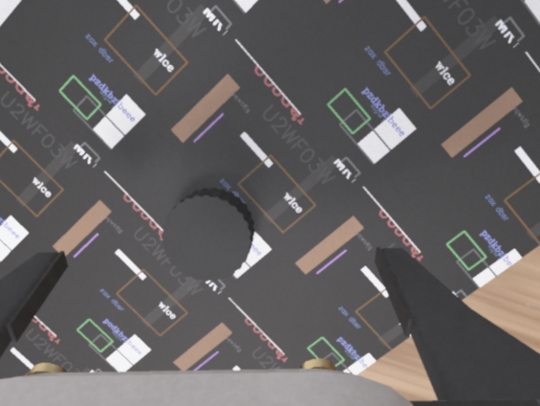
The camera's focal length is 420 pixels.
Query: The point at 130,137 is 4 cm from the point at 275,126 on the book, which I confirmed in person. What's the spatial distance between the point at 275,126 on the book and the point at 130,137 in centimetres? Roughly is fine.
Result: 4 cm
